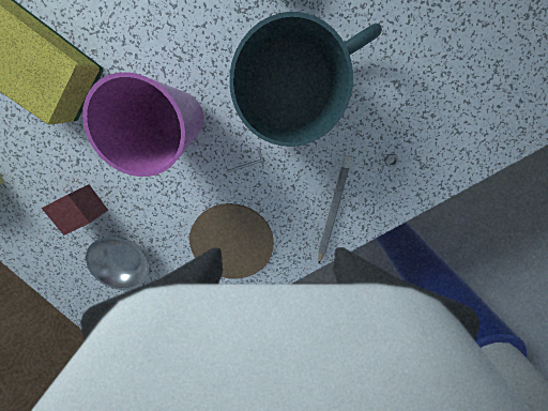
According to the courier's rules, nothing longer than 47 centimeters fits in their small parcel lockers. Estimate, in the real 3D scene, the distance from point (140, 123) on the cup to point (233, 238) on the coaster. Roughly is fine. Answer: It comes to 16 centimeters.
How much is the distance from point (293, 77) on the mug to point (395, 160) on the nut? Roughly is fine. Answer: Roughly 14 centimeters in a straight line.
